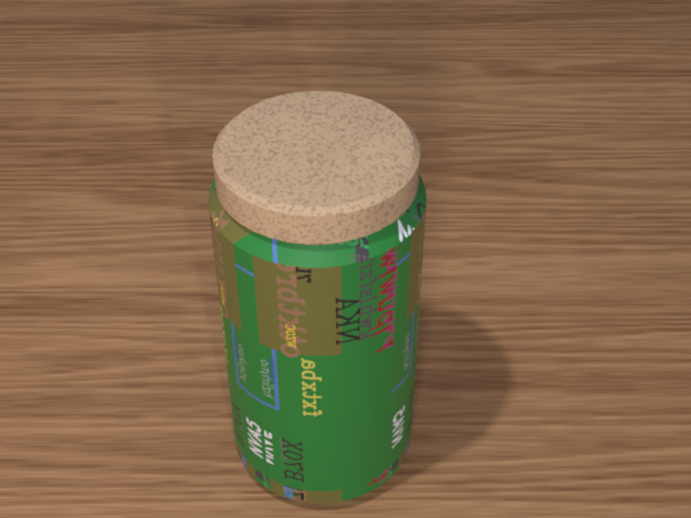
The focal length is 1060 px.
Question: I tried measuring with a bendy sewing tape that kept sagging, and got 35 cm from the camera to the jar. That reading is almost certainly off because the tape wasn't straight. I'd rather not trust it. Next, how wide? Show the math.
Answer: Depth ≈ 36.1 cm
Edge pixels: (220, 307), (420, 285)
Apparent size = √((420 - 220)² + (307 - 285)²) = 201 px
Real size = depth × apparent size / focal length = 36.1 × 201 / 1060 = 6.8 cm
